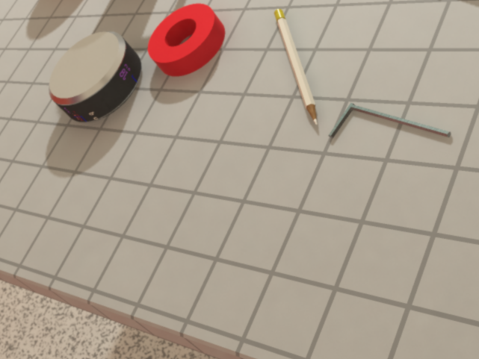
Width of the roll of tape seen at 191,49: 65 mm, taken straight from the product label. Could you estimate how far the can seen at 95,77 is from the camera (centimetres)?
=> The can seen at 95,77 has a depth from the camera of 66.3 cm.
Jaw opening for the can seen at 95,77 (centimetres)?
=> Measured across, the can seen at 95,77 comes to 8.1 cm.
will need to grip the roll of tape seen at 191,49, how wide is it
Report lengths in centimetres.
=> The true width of the roll of tape seen at 191,49 is 6.5 cm.
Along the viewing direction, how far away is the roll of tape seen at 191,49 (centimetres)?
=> The roll of tape seen at 191,49 is at a depth of 63.8 cm.
